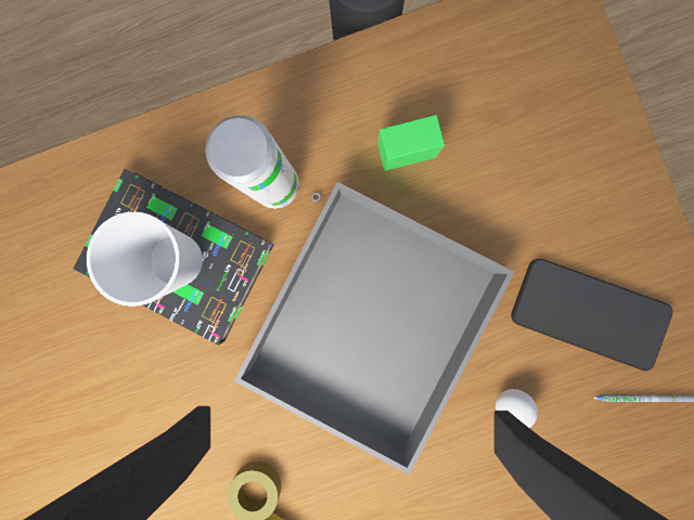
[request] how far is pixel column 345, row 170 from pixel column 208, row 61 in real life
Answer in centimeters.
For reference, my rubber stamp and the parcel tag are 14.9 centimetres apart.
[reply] Approximately 114.1 centimetres.
